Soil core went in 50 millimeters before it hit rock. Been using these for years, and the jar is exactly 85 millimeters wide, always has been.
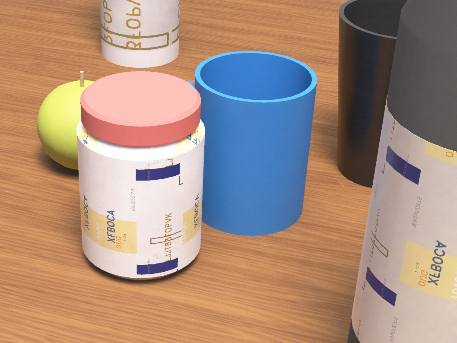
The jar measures 85 millimeters across.
